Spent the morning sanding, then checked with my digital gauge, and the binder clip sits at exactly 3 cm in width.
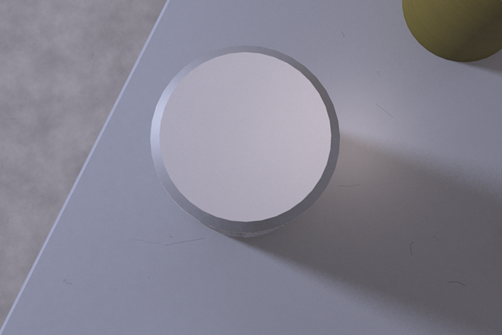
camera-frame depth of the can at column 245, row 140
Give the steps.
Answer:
Real size ≈ 7.3 cm
Edges: (178, 72), (311, 205)
Size in pixels = √((311 − 178)² + (205 − 72)²) = 188 px
Focal length ≈ 650 px
Distance from the camera = focal length × real size ÷ size in pixels = 650 × 7.3 ÷ 188 = 25.2 cm
